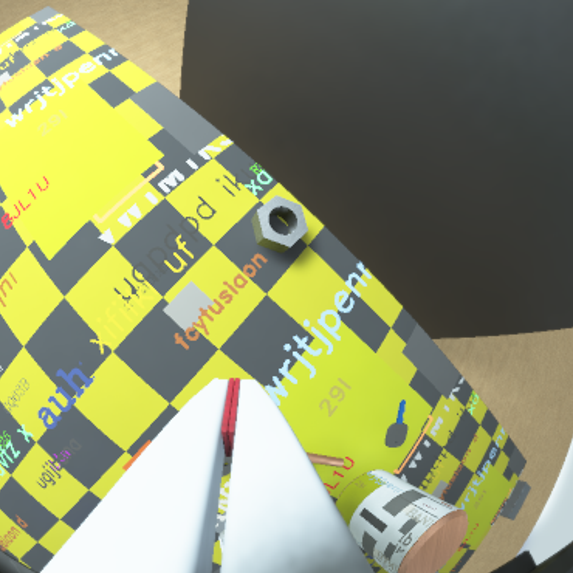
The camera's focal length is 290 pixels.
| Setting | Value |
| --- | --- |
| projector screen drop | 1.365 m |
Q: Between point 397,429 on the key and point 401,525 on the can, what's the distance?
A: 0.109 m
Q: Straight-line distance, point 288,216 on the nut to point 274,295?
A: 0.067 m
